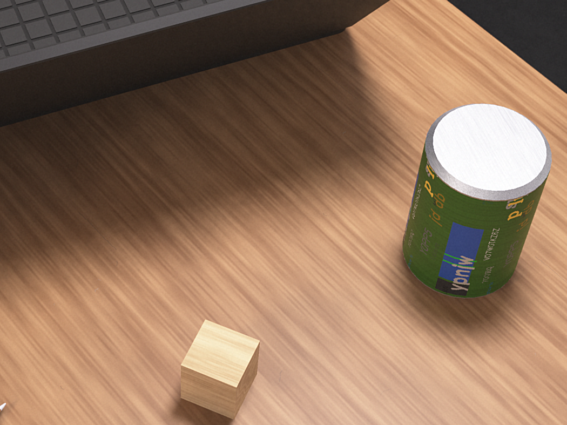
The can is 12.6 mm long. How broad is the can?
7.2 cm
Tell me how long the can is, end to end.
That 12.6 mm doesn't fit this picture. I'd estimate 12.6 cm.
